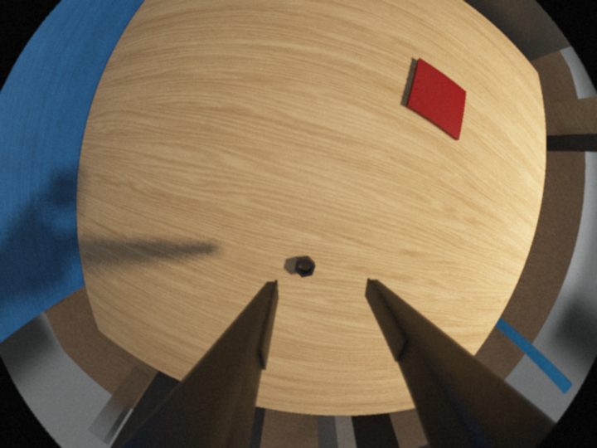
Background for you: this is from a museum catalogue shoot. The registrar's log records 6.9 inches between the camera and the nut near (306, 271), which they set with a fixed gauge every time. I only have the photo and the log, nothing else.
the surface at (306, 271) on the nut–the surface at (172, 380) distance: 53.4 inches
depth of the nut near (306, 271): 6.9 inches
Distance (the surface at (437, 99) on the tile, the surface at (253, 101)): 6.9 inches
